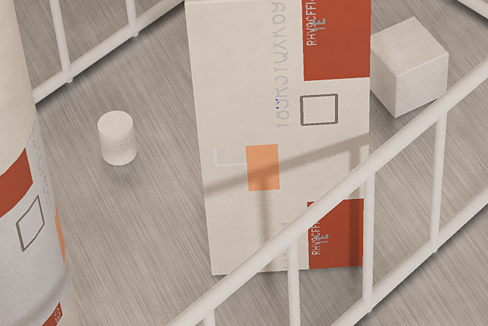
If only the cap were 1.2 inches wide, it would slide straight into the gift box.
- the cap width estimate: 0.7 inches
